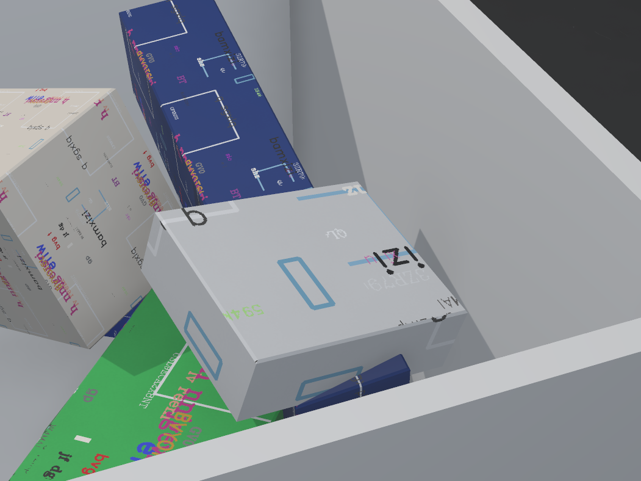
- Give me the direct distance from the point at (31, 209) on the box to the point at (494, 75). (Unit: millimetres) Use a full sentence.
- The distance from the point at (31, 209) on the box to the point at (494, 75) is 171 millimeters.
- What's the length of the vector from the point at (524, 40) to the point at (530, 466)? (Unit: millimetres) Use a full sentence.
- Taking depth into account, the point at (524, 40) and the point at (530, 466) are 616 millimeters apart.
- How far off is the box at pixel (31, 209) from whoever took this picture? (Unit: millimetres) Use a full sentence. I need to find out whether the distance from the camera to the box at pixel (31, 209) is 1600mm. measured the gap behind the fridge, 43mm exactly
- The box at pixel (31, 209) is at a depth of 431 millimeters.
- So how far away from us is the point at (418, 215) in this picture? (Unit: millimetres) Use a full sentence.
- Seen from the camera, the point at (418, 215) lies at a depth of 537 millimeters.
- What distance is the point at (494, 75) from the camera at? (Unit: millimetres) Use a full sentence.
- The z-distance from the camera to the point at (494, 75) is 435 millimeters.
